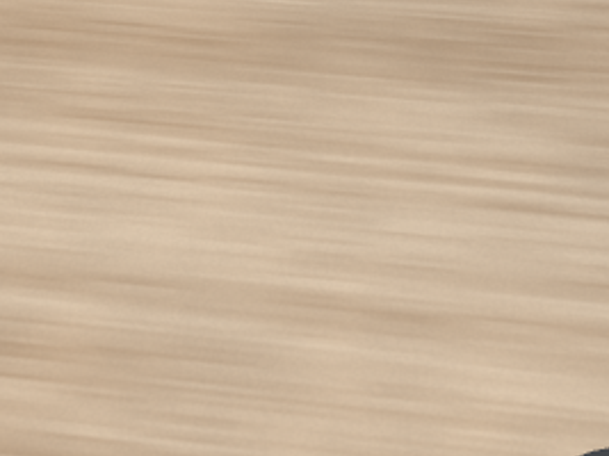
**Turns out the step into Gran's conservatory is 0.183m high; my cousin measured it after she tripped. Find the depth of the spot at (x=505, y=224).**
Approx. 0.233m.

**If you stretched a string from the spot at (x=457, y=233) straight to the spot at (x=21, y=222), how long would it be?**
Approx. 0.081m.

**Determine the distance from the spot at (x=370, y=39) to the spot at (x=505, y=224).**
Approx. 0.053m.

